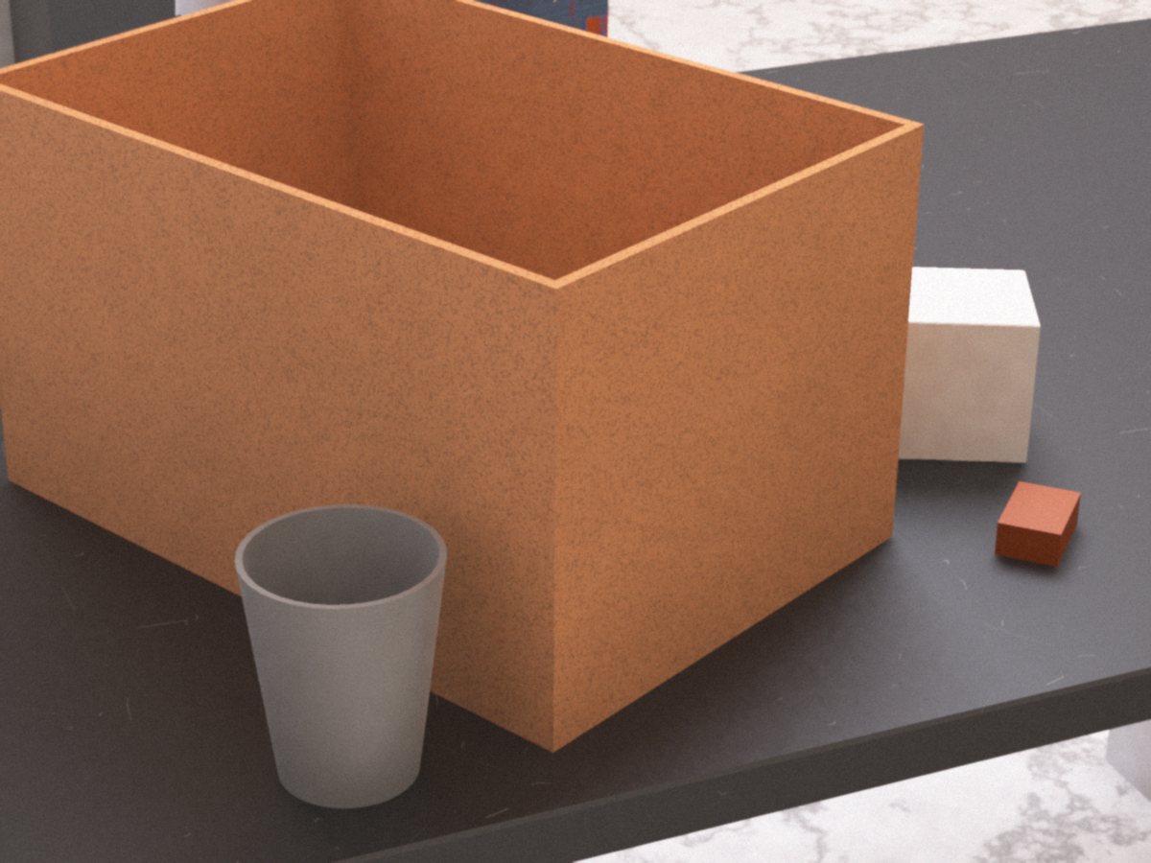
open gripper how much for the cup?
7.5 cm

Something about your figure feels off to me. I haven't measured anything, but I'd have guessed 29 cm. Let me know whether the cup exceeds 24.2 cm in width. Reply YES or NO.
NO

